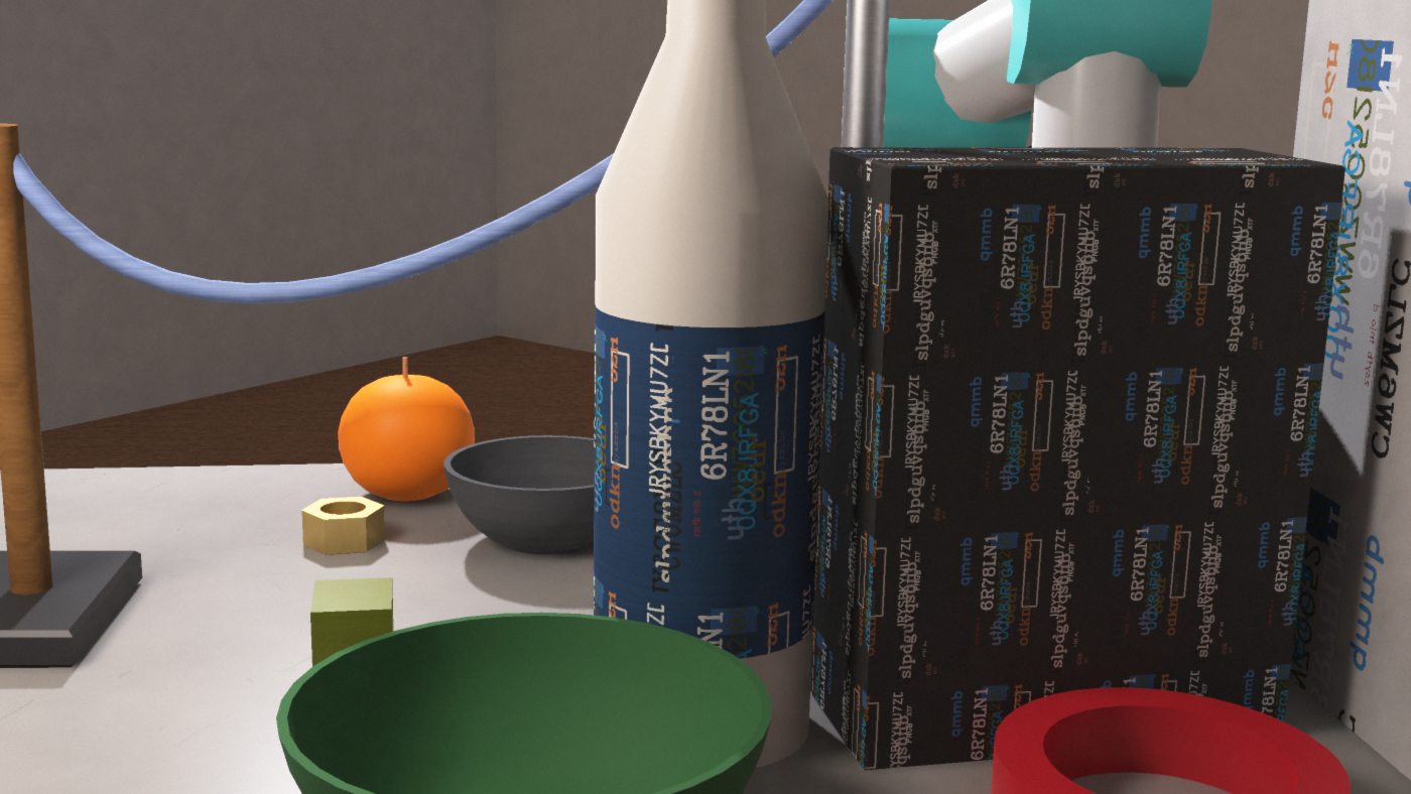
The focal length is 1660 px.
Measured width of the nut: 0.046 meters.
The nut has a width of 0.046 meters.
